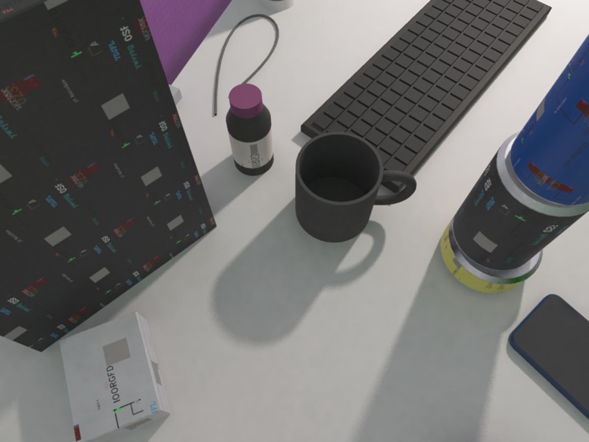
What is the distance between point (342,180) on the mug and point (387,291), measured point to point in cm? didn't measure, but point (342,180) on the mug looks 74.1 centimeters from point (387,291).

12.6 cm.

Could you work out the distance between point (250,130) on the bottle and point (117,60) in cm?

18.5 cm.

